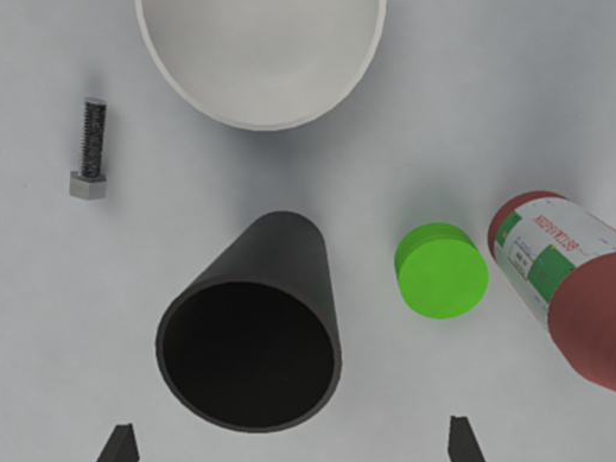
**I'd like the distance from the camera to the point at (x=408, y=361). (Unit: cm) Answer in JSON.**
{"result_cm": 31}

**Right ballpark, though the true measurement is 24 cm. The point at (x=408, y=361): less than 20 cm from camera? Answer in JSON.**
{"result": false}

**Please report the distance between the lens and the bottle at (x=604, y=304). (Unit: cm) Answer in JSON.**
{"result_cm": 13}

